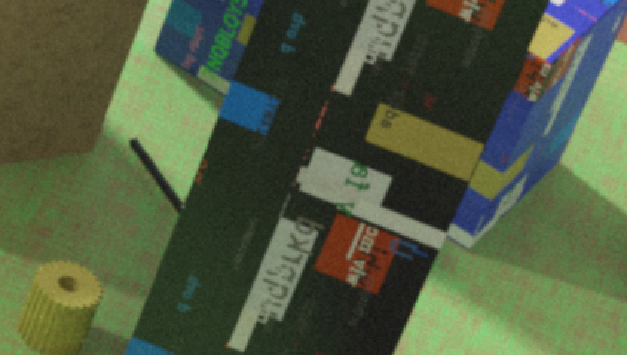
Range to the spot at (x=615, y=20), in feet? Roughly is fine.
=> 5
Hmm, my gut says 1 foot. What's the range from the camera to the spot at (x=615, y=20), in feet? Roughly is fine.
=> 5
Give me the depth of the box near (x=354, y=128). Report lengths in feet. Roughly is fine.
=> 4
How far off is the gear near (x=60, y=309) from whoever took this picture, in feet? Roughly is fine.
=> 4
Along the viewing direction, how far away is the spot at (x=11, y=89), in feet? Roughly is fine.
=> 4
